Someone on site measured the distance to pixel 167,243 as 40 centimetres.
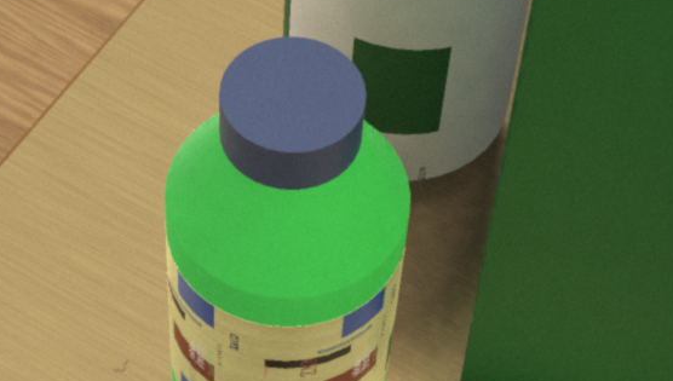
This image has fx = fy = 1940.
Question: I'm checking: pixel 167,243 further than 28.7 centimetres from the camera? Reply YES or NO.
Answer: YES.

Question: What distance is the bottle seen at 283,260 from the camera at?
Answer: 37.8 centimetres.

